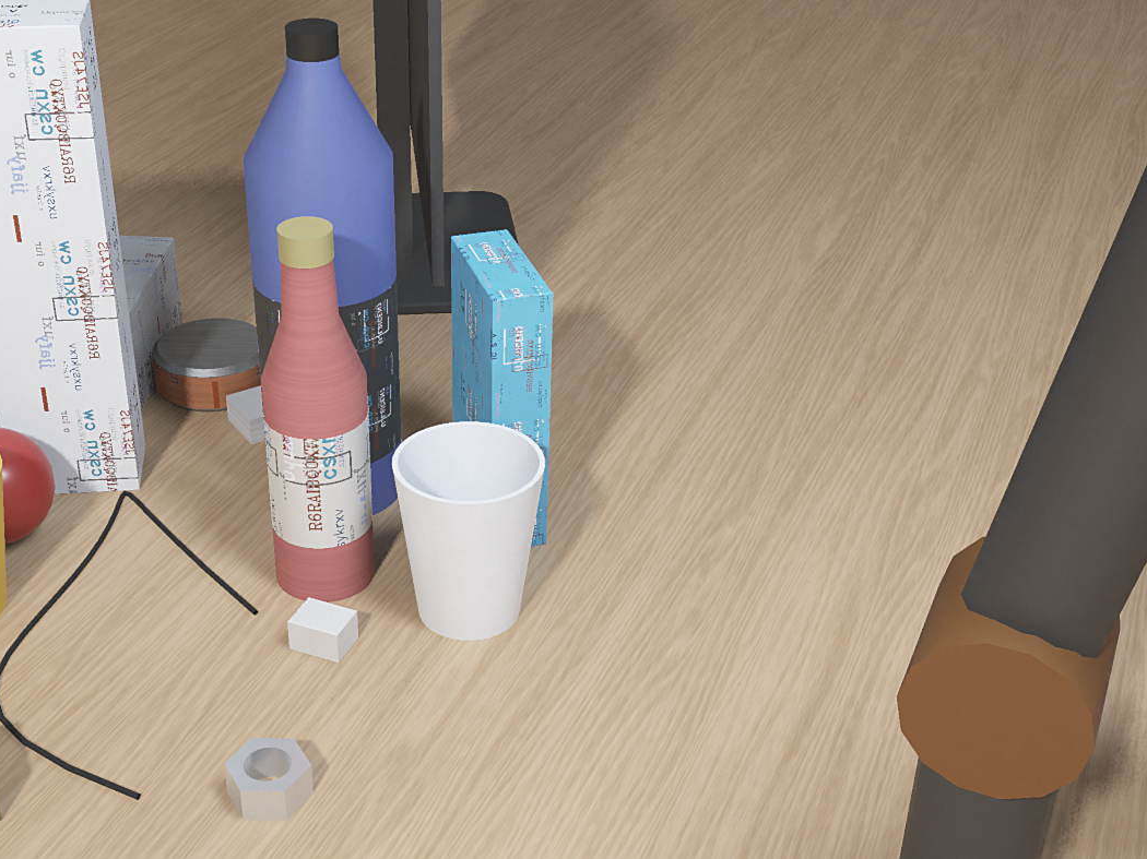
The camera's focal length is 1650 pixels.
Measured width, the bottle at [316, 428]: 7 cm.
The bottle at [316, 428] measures 7 cm across.
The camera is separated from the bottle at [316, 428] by 111 cm.
